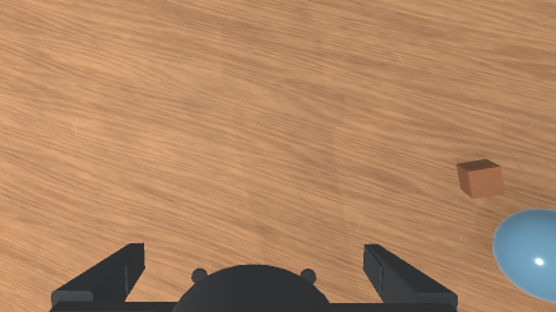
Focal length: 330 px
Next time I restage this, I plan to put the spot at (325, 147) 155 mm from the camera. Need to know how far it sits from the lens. 305 mm
